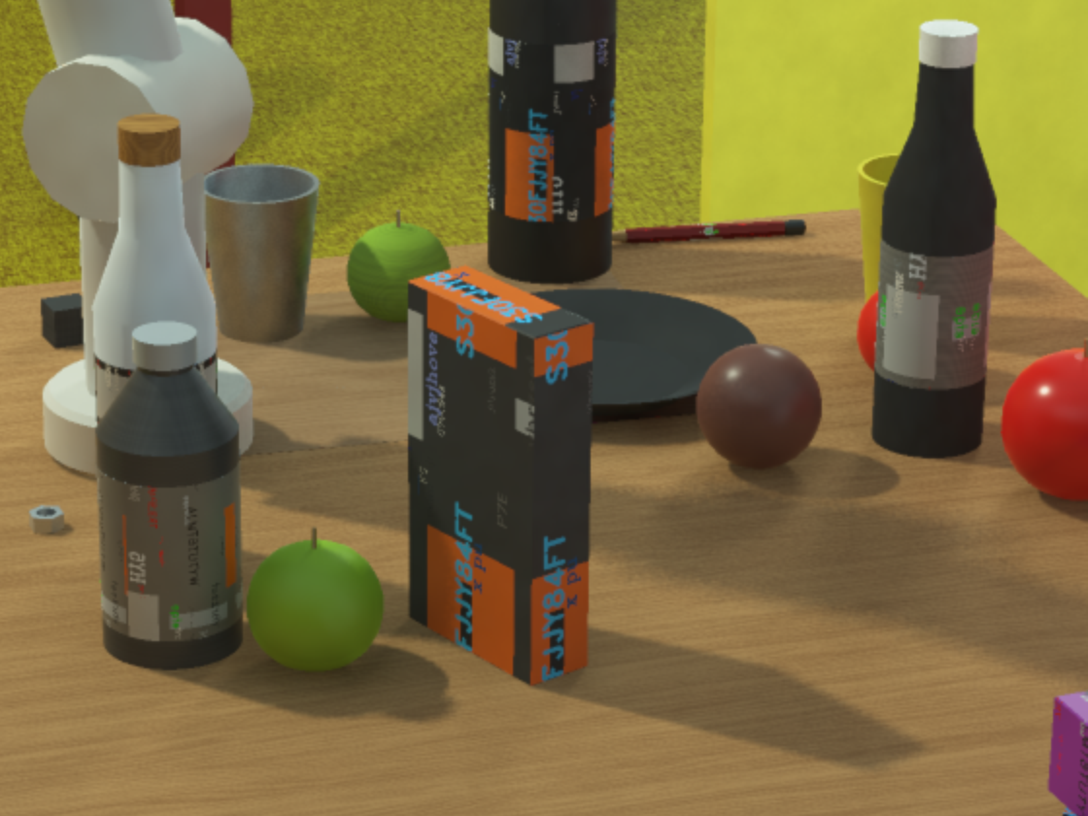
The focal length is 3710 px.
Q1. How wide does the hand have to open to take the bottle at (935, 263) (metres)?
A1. 0.06m

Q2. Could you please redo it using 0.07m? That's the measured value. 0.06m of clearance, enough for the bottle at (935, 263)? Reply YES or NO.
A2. NO

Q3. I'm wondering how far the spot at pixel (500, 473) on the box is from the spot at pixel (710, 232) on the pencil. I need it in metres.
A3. 0.74m

